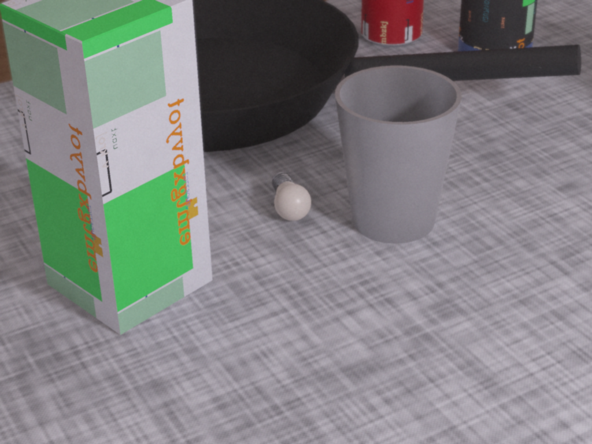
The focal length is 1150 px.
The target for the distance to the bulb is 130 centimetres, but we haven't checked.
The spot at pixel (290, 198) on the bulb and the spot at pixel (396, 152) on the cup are 9 centimetres apart.
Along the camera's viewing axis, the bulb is 75.4 centimetres out.
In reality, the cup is 6.8 centimetres wide.
